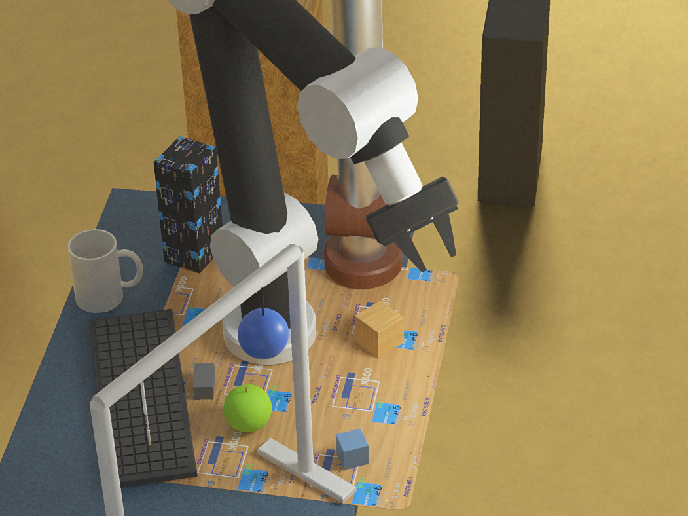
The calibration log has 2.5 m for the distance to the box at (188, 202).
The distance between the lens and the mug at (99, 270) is 2.5 m.
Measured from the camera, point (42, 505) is 2.3 m away.
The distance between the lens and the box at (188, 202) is 2.5 m.
